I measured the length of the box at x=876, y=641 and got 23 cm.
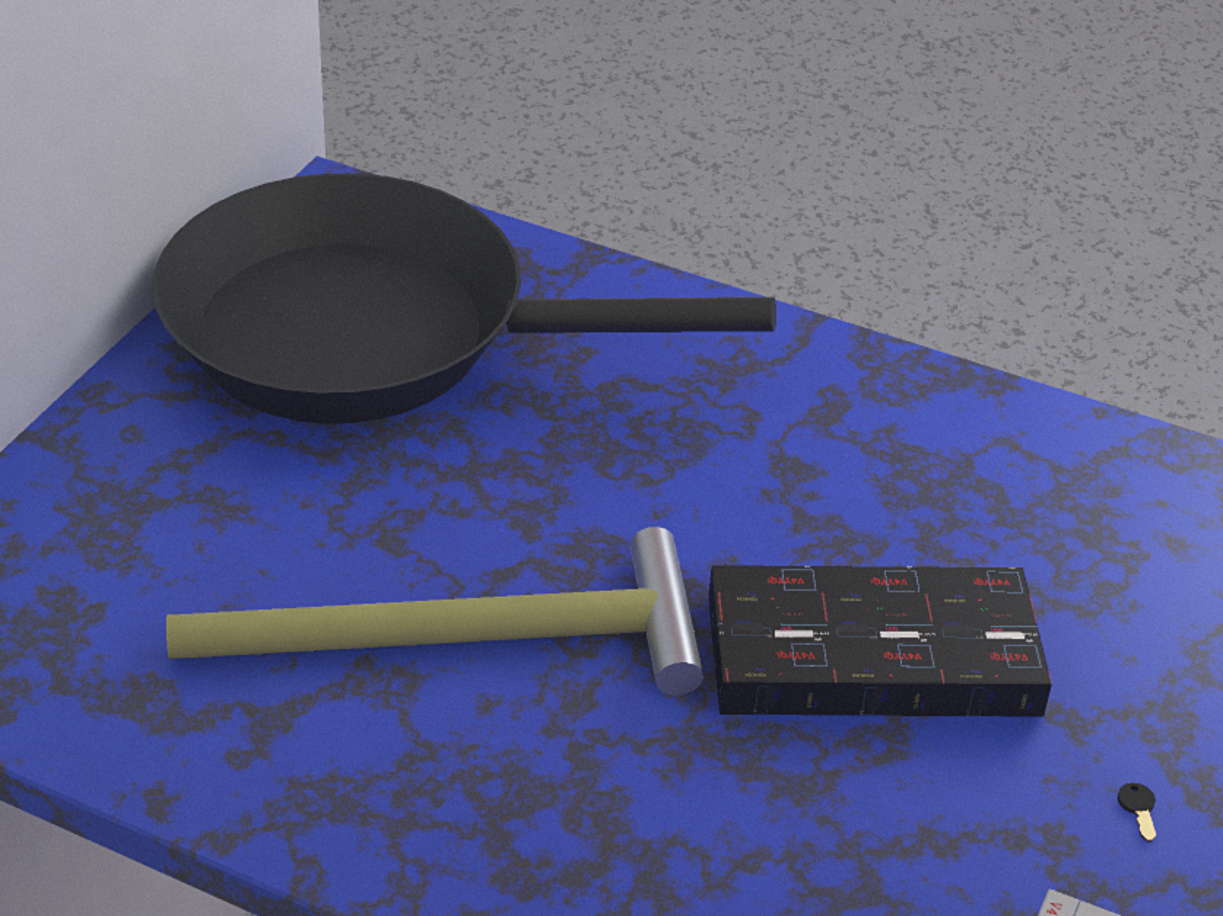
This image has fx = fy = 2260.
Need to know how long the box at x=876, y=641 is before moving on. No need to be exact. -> 23 cm
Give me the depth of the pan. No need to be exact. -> 192 cm
